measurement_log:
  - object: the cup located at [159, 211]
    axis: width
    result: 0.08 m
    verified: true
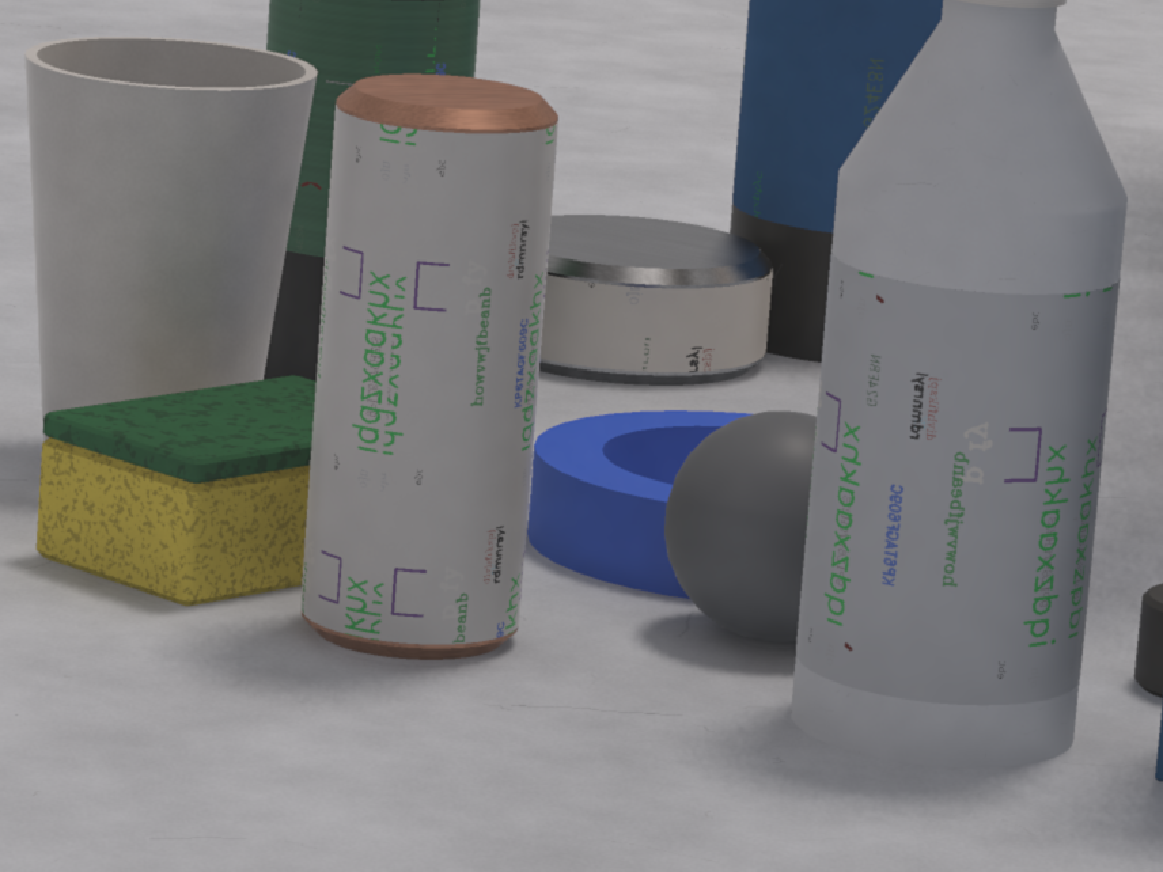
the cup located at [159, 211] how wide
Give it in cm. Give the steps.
Physical span ≈ 8.0 cm (your figure)
So the width is 8.0 cm.
